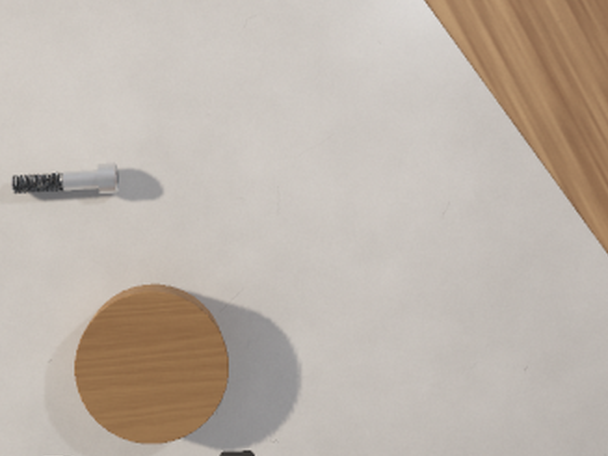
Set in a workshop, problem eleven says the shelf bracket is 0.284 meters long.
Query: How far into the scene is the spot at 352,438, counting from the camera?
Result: around 0.277 meters
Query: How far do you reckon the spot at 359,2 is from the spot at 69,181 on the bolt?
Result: around 0.142 meters
